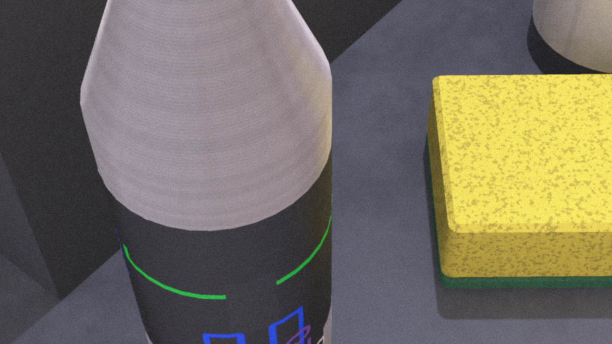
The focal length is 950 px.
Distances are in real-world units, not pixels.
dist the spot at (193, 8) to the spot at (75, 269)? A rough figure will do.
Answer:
6 inches
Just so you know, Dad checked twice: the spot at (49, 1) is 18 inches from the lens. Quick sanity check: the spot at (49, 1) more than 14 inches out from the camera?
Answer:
yes
